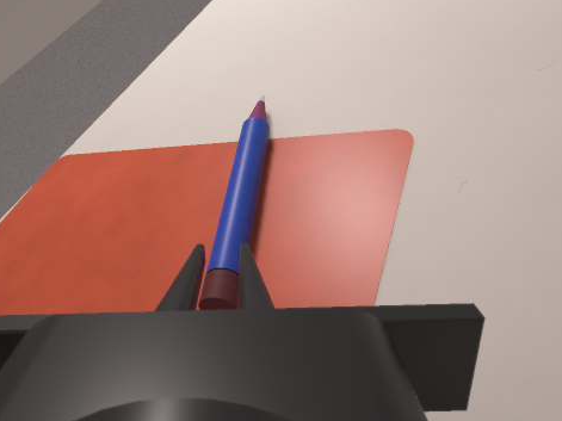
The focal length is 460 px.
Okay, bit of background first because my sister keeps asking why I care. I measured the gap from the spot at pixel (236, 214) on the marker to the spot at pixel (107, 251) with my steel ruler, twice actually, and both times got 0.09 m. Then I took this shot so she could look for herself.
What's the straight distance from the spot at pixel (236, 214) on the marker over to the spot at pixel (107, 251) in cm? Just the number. 9
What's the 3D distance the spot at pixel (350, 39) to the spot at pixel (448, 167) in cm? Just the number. 15.3
